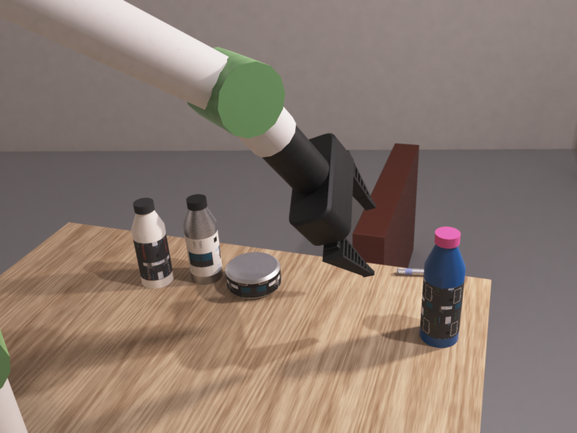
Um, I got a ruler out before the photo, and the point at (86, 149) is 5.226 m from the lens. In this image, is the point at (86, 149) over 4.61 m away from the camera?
Yes.
